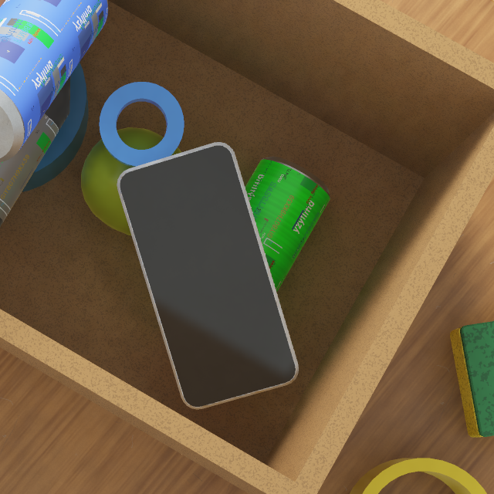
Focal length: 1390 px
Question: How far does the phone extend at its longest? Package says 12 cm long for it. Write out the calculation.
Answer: True size ≈ 12.0 cm, as given
Answer: 12.0 cm
